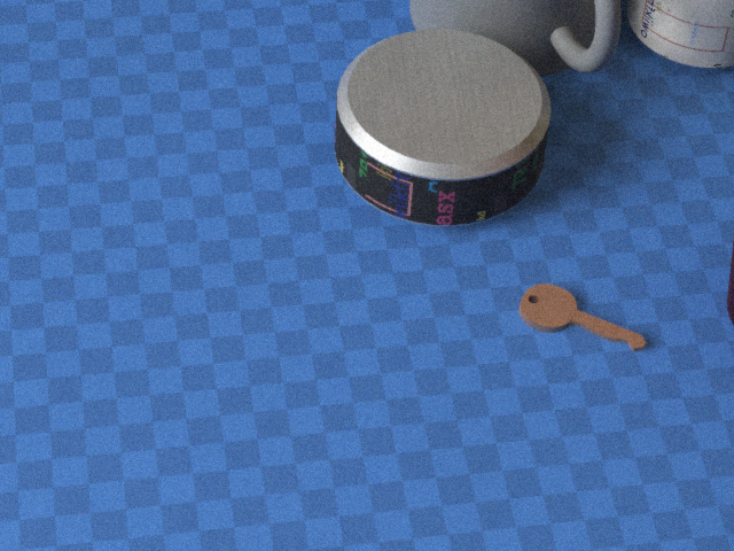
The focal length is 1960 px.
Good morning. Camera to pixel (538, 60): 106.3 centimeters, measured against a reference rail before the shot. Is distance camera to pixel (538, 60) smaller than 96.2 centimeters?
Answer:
no
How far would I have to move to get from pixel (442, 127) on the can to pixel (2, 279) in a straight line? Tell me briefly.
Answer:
It comes to 22.9 centimeters.
